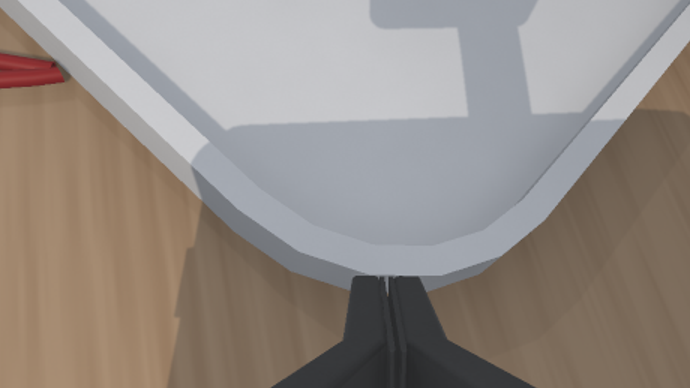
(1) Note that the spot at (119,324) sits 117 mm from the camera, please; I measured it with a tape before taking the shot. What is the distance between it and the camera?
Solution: The stated value is 117 mm.
